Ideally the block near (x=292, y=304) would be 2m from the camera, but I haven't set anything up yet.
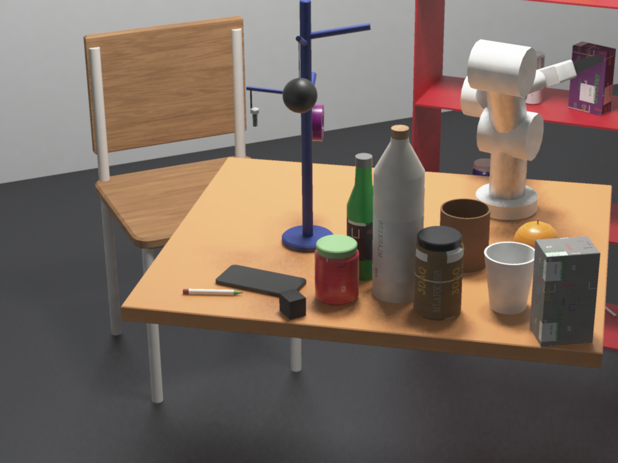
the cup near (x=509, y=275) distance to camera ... 2.35m
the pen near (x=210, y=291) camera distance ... 2.47m
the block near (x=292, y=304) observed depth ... 2.37m
